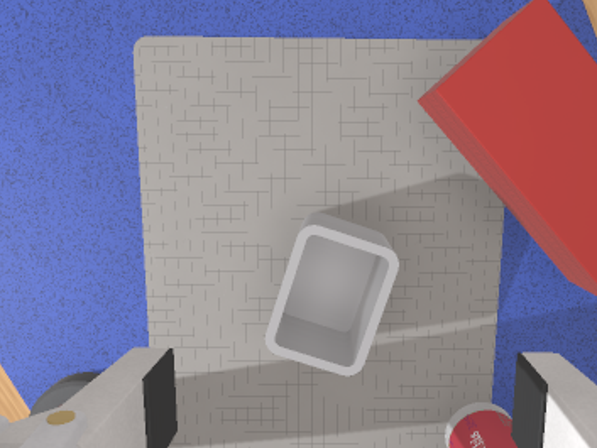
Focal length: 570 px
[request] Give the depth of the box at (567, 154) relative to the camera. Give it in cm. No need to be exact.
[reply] 36 cm
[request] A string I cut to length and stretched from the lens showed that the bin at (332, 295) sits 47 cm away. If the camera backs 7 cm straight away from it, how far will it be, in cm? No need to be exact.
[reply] 54 cm
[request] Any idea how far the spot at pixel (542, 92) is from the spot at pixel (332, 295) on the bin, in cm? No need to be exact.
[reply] 22 cm
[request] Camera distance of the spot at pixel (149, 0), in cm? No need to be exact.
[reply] 45 cm
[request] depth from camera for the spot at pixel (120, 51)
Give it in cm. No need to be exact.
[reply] 46 cm
